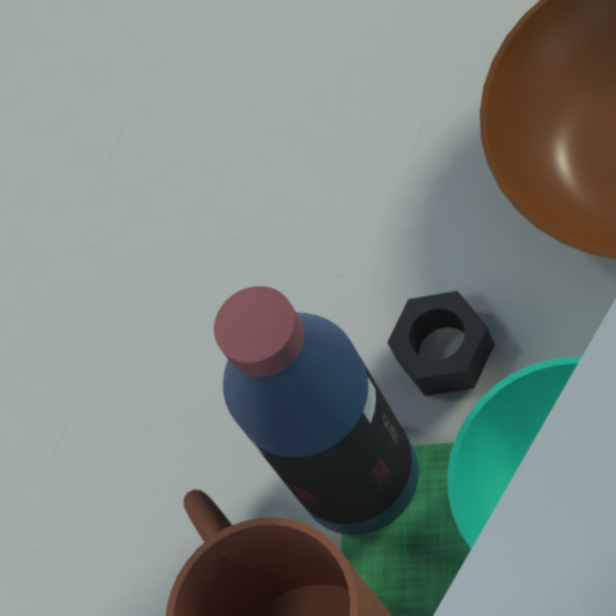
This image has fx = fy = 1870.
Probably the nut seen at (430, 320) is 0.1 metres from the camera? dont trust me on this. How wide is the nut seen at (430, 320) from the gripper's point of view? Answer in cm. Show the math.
Depth ≈ 80.5 cm
Endpoints: (405, 371), (477, 315)
Size in pixels = √((477 - 405)² + (371 - 315)²) = 91 px
Real size = depth × size in pixels / focal length = 80.5 × 91 / 1870 = 3.9 cm
